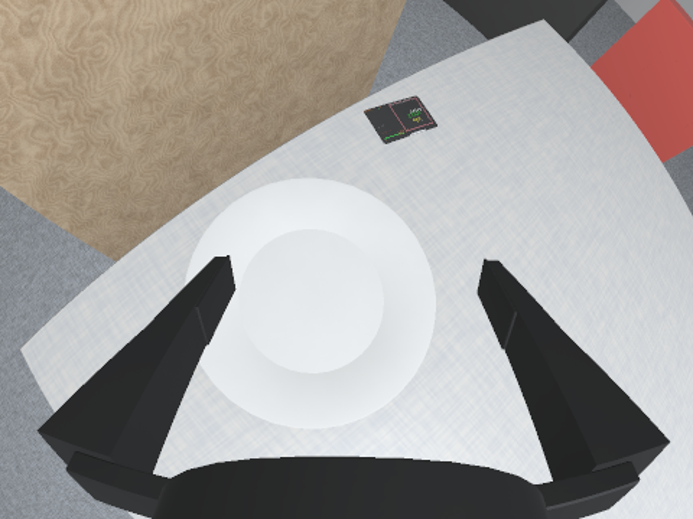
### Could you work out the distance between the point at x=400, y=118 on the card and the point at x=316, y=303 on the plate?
255 mm

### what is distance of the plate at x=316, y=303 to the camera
358 mm

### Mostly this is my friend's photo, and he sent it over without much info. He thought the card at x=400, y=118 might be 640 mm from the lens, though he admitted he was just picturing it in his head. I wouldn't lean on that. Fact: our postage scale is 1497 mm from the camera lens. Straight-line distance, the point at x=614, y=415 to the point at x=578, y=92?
703 mm

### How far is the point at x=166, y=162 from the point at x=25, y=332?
864 mm

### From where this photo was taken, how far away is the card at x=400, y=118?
435 mm

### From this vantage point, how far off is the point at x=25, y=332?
921 mm

